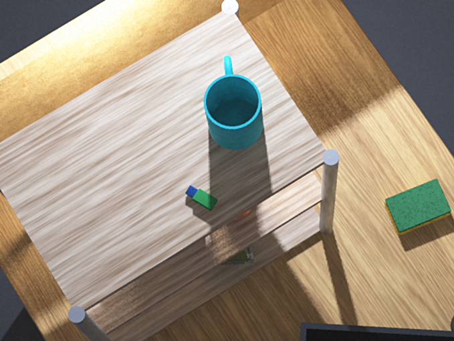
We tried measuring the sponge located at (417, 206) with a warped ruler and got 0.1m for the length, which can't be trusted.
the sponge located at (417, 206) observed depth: 2.03m.
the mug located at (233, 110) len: 0.11m.
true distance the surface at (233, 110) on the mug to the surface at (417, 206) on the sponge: 0.45m.
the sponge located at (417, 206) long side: 0.09m.
